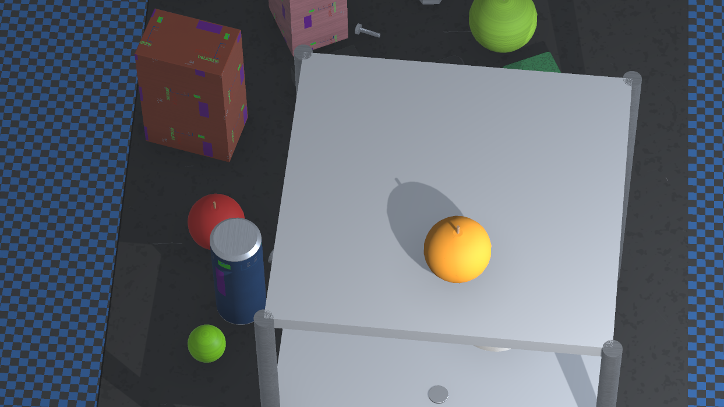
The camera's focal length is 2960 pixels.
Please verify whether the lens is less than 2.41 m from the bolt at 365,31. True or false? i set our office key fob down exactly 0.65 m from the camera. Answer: false
